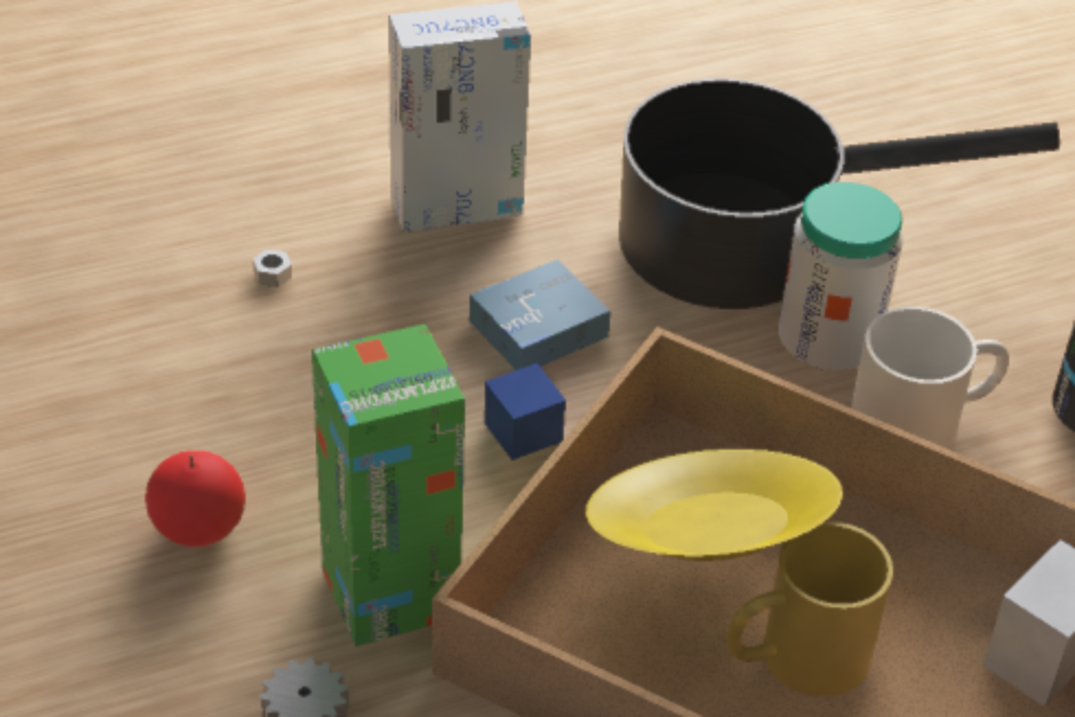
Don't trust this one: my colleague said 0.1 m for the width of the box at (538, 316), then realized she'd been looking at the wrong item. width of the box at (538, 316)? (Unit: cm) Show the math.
Depth ≈ 163.4 cm
Endpoints: (488, 337), (594, 293)
Apparent size = √((594 − 488)² + (337 − 293)²) = 115 px
Focal length ≈ 2190 px
True size = depth × apparent size / focal length = 163.4 × 115 / 2190 = 8.6 cm
